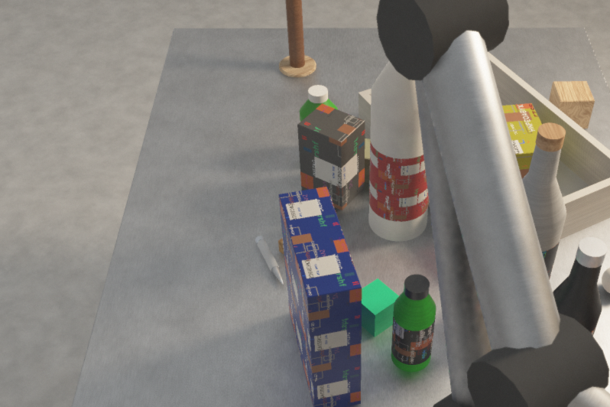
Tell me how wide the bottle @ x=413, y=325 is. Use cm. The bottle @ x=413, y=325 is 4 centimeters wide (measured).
4 centimeters
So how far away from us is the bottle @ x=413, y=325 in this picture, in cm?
Around 79 centimeters
